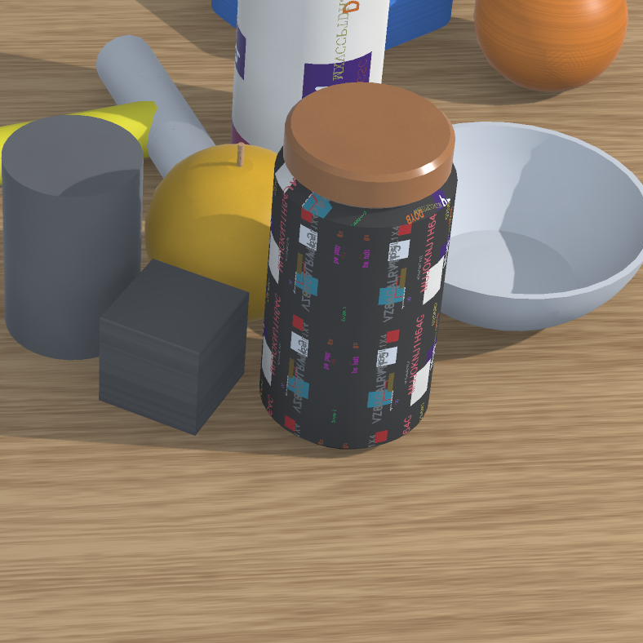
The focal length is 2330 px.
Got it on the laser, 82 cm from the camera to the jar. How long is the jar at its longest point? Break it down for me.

Distance ≈ 82.0 cm, as given
Edge pixels: (330, 447), (377, 83)
Apparent size = √((377 - 330)² + (447 - 83)²) = 367 px
Real size = distance · apparent size / focal length = 82.0 · 367 / 2330 = 12.9 cm
